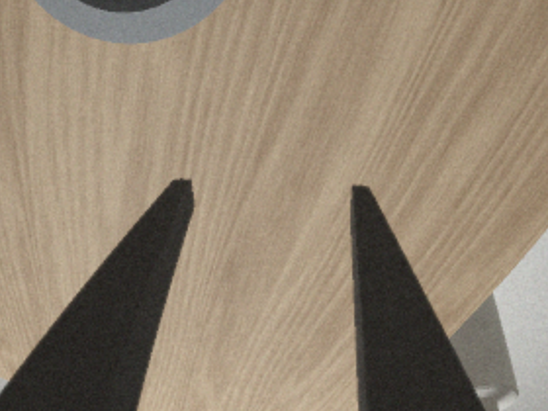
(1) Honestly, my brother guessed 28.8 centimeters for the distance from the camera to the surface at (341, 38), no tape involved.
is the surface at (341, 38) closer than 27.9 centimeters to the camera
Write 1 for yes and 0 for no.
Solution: 1
